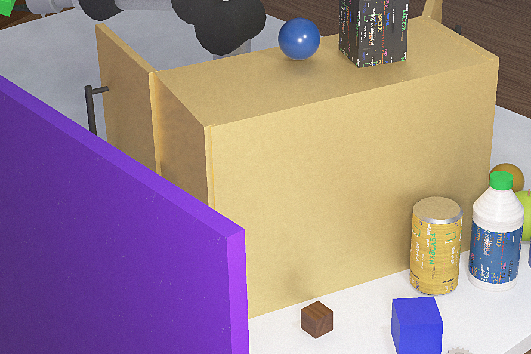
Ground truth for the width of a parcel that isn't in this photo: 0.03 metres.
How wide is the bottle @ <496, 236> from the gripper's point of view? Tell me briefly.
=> Somewhere near 0.06 metres.
